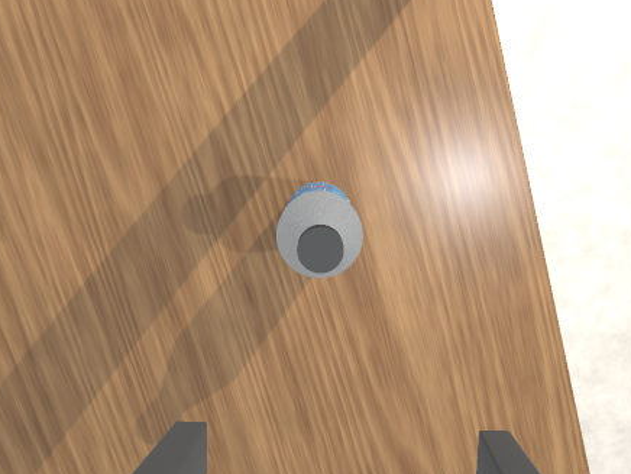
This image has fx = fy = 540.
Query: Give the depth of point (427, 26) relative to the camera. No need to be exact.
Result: 0.51 metres.
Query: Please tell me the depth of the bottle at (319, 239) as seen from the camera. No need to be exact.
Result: 0.34 metres.
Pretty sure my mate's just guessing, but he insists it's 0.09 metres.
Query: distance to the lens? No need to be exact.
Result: 0.34 metres.
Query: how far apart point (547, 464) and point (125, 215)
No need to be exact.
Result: 0.52 metres.
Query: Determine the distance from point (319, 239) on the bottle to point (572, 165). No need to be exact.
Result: 1.05 metres.
